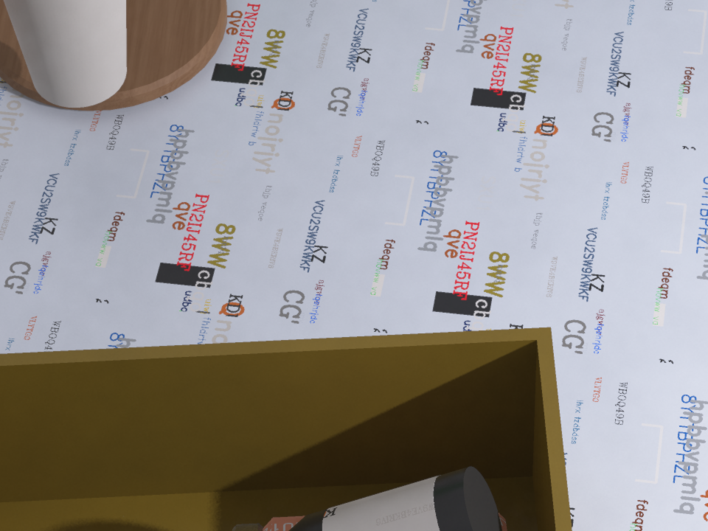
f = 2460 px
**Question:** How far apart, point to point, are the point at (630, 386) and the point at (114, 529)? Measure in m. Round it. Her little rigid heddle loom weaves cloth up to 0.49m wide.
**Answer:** About 0.29m.

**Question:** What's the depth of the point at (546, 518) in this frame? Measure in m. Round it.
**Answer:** Roughly 1.19m from the viewpoint.

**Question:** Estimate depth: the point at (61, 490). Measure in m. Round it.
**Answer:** Looks like 1.28m.

